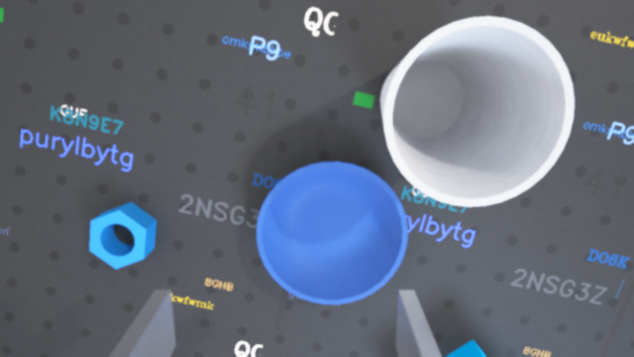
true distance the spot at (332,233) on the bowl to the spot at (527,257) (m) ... 0.123
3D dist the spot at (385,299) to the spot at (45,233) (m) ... 0.218
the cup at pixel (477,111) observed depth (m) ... 0.233
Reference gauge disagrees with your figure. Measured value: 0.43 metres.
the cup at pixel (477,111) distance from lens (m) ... 0.43
